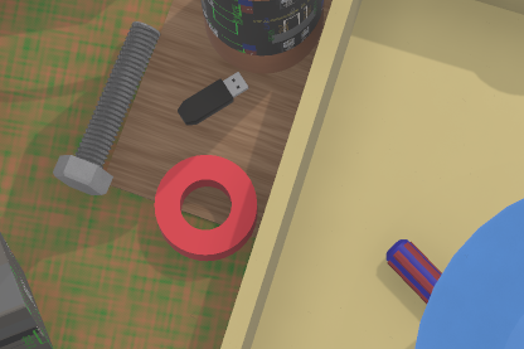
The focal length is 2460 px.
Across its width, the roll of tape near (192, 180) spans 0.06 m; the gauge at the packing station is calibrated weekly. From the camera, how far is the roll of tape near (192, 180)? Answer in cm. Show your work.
Real size = 6.0 cm (given)
Edge pixels: (155, 207), (256, 207)
Size in the image = 256 - 155 = 101 px
Distance = focal length * real size / size in the image = 2460 * 6.0 / 101 = 146.1 cm
